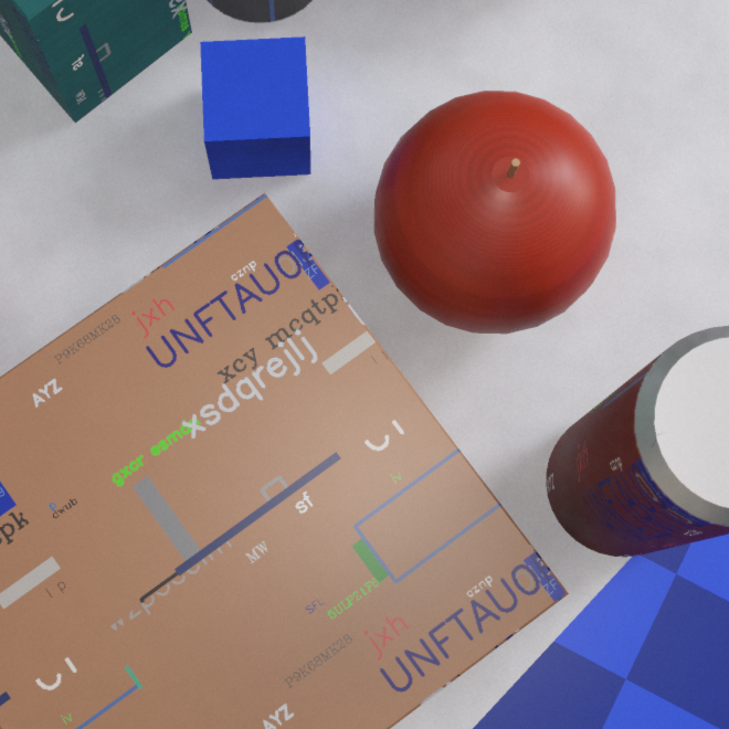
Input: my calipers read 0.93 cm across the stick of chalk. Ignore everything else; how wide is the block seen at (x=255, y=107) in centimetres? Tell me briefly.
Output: The block seen at (x=255, y=107) measures 3.7 cm across.
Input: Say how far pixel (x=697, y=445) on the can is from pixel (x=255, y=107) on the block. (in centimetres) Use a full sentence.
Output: A straight line from pixel (x=697, y=445) on the can to pixel (x=255, y=107) on the block would be 20.3 cm long.
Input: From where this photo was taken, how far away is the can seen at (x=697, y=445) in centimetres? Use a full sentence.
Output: Along the camera's viewing axis, the can seen at (x=697, y=445) is 32 cm out.
